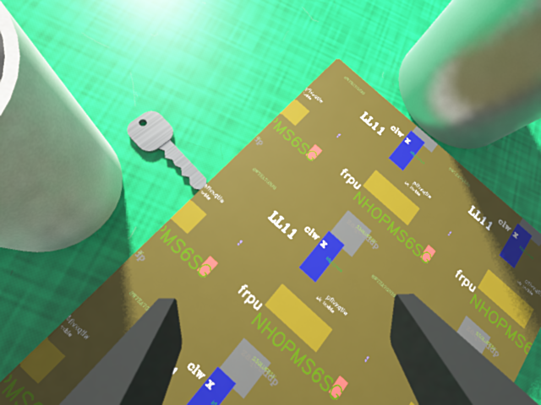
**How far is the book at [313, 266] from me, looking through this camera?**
14.5 centimeters

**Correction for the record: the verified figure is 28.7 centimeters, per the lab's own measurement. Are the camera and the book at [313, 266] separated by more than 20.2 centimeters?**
Yes

